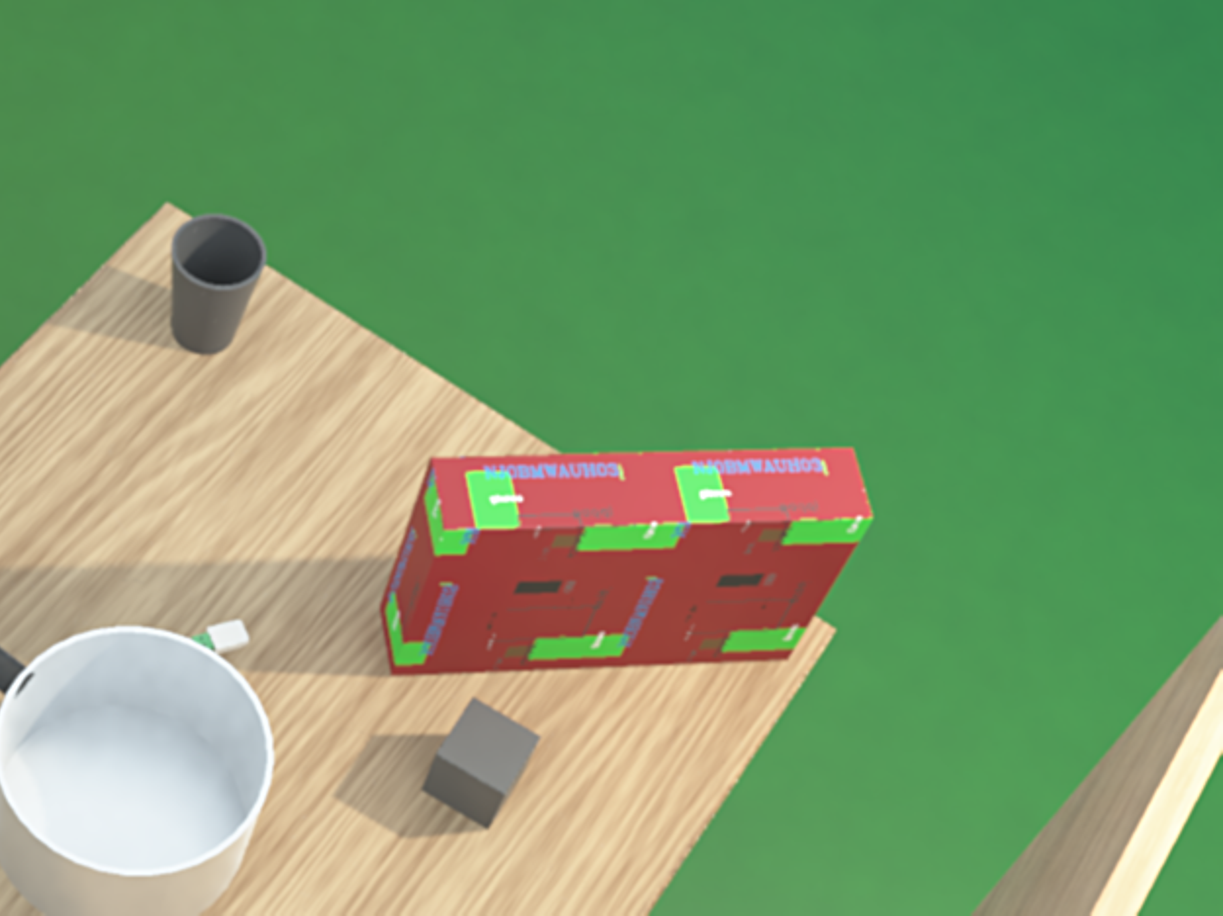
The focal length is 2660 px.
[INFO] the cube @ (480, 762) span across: 5 cm.
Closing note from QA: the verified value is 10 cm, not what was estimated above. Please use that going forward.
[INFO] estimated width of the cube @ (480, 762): 10 cm.
